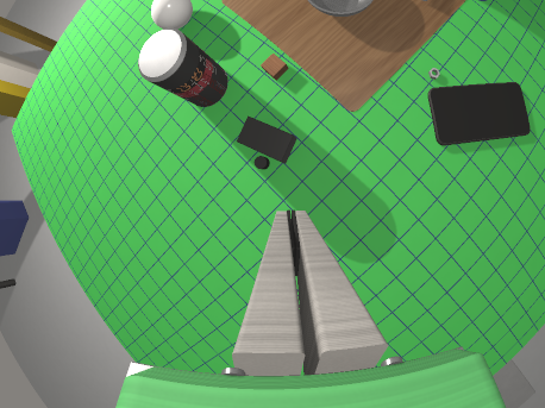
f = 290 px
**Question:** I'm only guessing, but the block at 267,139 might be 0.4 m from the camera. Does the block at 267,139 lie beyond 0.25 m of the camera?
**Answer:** yep

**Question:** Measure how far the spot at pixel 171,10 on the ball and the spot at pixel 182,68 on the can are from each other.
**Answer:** My estimate is 0.16 m.

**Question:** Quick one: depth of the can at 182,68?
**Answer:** It's roughly 0.26 m from the lens.

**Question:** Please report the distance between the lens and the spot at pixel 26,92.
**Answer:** Roughly 0.97 m from the viewpoint.

